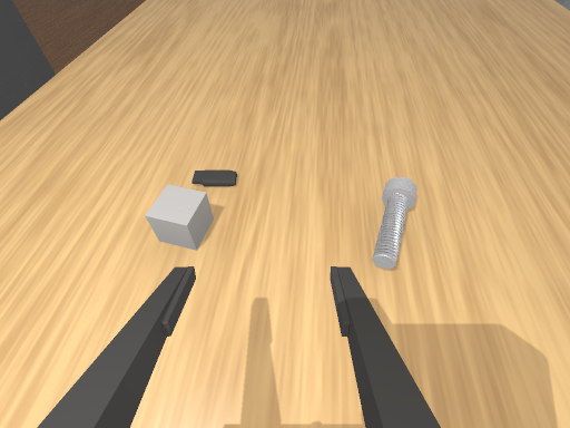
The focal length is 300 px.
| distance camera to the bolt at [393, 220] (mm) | 214 |
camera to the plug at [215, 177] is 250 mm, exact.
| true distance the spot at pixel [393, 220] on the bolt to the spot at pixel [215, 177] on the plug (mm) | 146 |
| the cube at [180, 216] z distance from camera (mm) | 195 |
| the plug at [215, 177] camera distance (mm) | 250 |
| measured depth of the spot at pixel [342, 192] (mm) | 252 |
